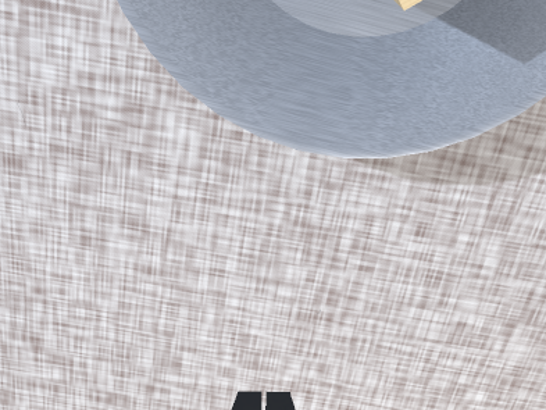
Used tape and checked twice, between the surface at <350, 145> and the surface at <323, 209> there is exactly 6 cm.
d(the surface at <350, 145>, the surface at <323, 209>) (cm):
6
